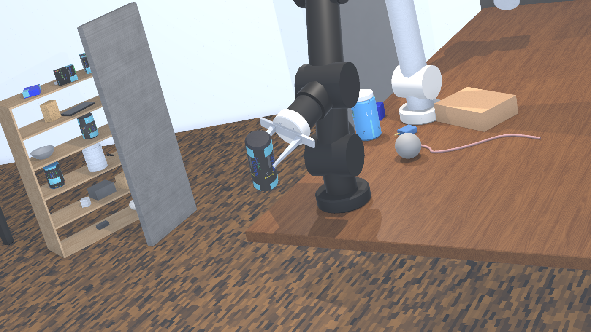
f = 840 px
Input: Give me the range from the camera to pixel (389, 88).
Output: 4.03 meters.
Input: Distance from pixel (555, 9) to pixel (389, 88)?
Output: 1.07 meters.
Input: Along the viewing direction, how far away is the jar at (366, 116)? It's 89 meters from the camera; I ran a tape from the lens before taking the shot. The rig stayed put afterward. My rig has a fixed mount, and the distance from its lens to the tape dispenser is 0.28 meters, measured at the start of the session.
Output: 89 meters can't be right. It looks like about 2.31 meters.
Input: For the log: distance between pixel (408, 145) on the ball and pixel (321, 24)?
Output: 0.45 meters.
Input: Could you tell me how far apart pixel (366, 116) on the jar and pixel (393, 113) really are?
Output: 0.21 meters.
